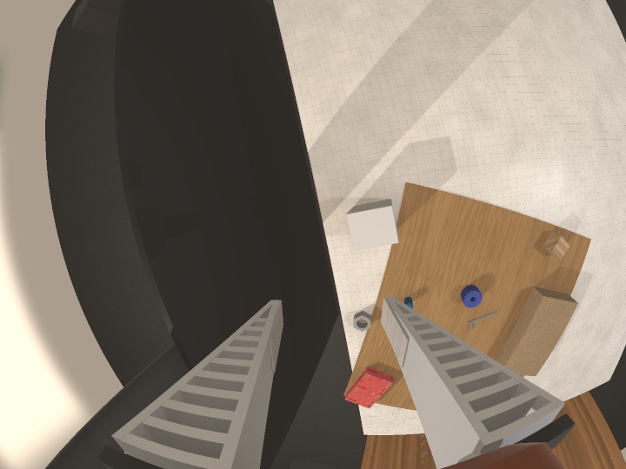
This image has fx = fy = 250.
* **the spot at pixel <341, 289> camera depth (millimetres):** 457
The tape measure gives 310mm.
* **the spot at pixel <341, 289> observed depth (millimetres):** 310
